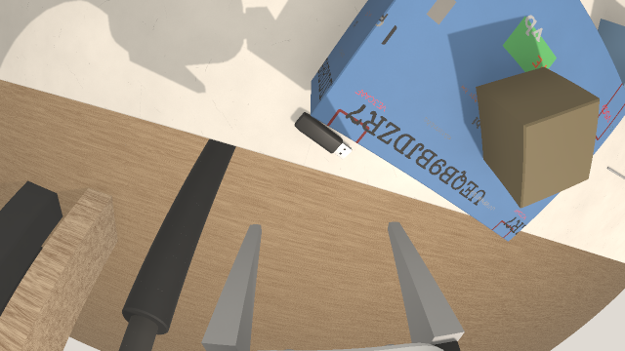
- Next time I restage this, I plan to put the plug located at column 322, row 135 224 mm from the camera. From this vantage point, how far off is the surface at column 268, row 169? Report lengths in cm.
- Looks like 135.6 cm.
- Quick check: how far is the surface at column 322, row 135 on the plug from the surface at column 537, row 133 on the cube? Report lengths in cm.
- It's about 16.5 cm.
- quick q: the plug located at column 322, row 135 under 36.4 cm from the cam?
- yes
